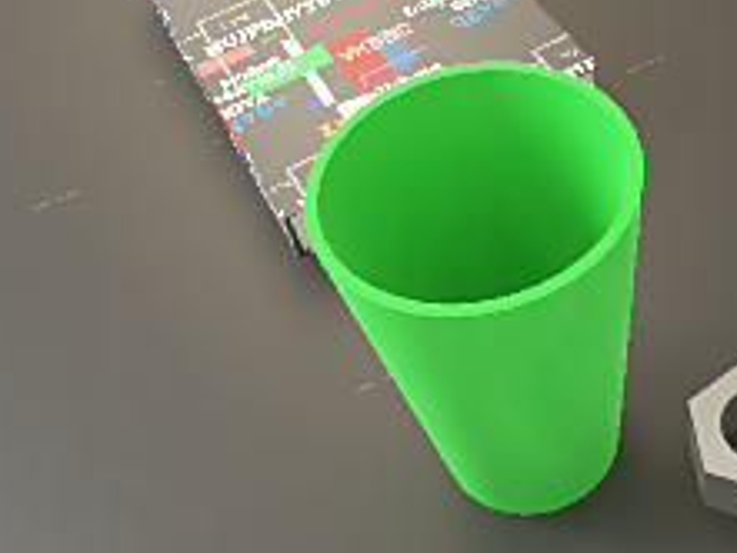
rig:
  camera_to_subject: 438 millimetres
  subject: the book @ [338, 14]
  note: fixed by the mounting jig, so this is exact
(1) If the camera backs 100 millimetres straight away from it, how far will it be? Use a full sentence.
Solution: That comes to 538 millimetres.
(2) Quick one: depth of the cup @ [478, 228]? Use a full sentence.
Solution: The camera is separated from the cup @ [478, 228] by 296 millimetres.
